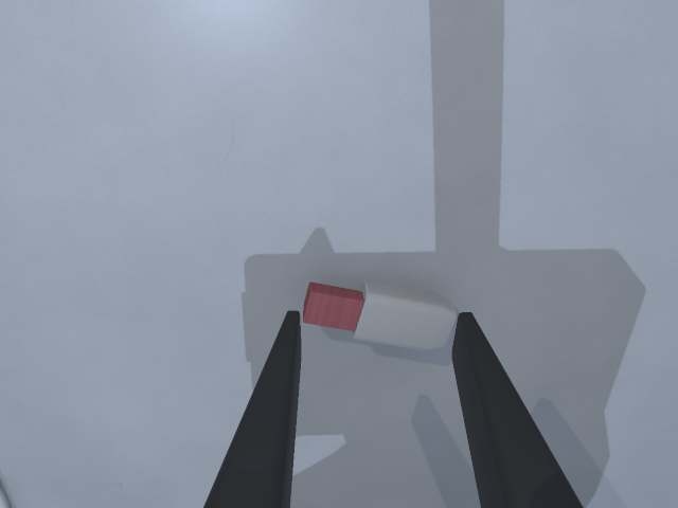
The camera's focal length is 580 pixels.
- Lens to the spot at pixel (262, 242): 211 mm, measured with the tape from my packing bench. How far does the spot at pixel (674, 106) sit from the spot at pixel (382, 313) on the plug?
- Roughly 121 mm.
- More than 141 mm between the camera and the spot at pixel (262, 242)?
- Yes.
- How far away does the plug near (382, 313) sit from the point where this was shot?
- Roughly 212 mm.
